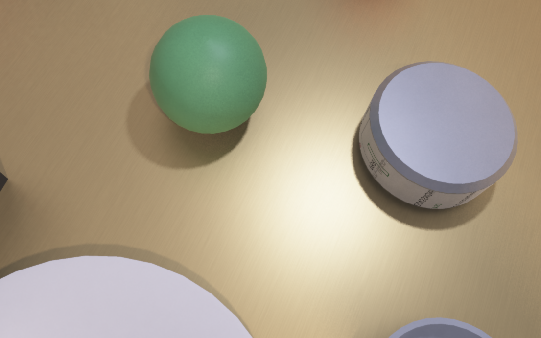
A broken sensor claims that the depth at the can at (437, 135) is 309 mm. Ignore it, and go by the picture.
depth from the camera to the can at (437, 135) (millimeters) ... 274
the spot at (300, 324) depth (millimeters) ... 264
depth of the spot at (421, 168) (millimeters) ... 266
